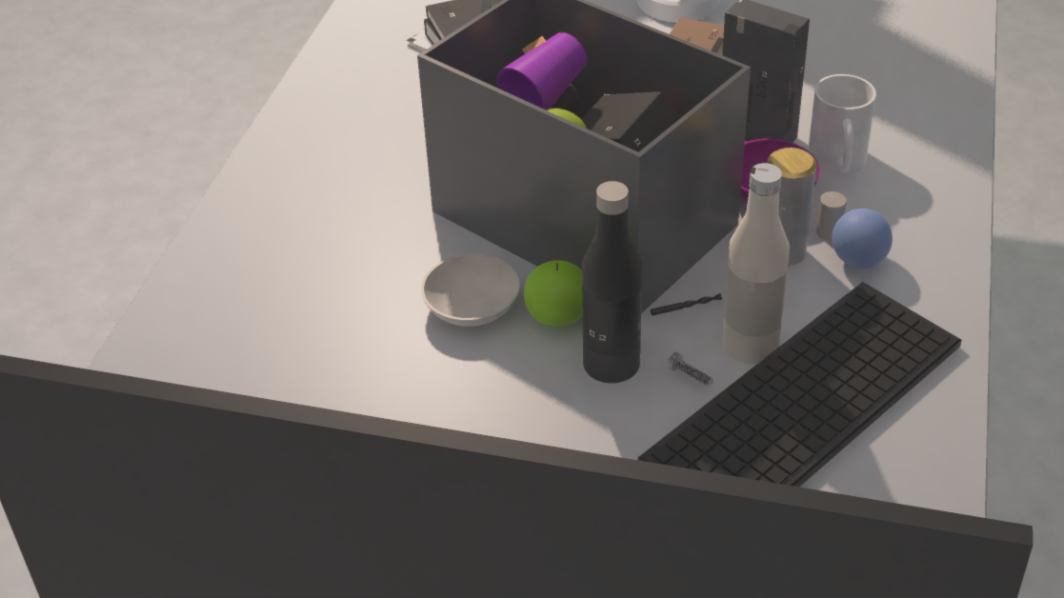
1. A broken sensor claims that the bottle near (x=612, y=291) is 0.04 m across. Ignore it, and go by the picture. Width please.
0.06 m
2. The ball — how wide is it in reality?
0.07 m
